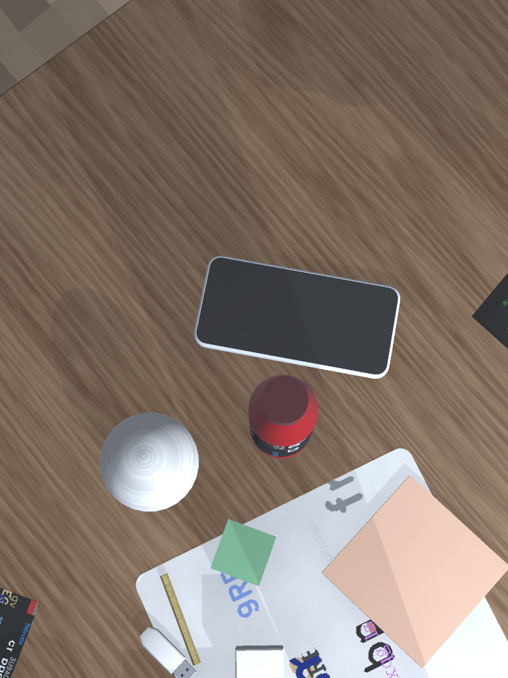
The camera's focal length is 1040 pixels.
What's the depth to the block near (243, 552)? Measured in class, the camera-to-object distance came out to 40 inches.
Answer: The camera is 40 inches from the block near (243, 552).
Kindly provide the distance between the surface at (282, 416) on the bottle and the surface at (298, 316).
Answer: 8.7 inches
